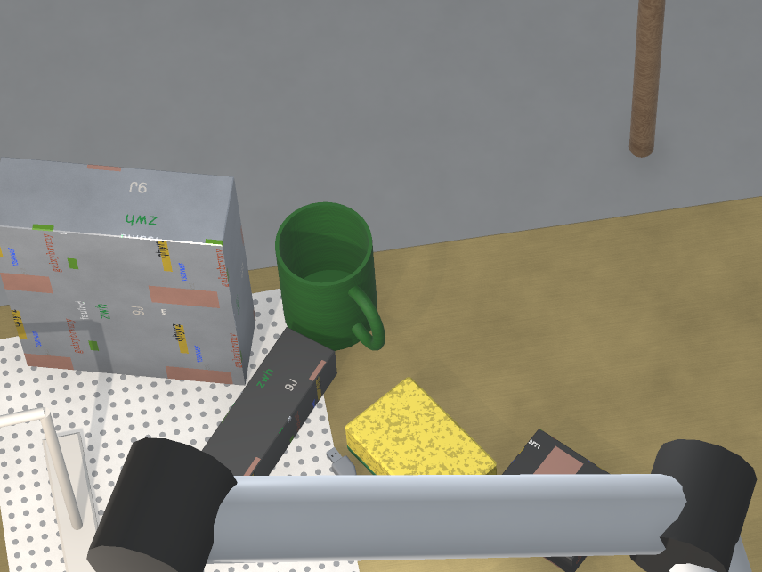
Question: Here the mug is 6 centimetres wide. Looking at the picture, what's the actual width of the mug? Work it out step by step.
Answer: Actual size ~ 6.0 cm (given)
Answer: 6.0 cm
